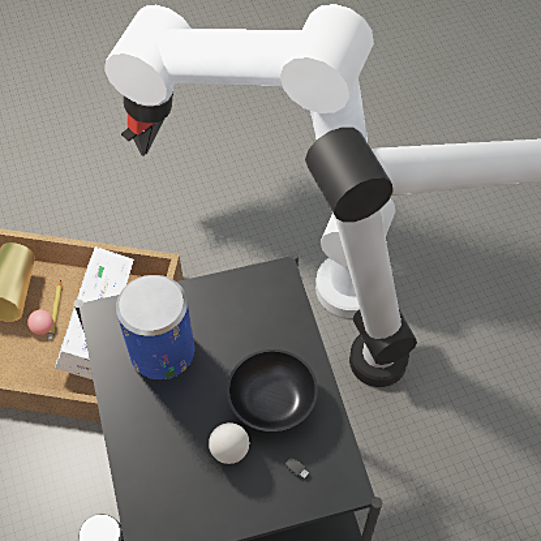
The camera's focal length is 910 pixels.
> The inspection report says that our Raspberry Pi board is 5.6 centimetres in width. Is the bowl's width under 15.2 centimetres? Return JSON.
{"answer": true}
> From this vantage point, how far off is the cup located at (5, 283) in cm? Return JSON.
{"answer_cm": 152.2}
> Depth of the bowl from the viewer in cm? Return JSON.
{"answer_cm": 102}
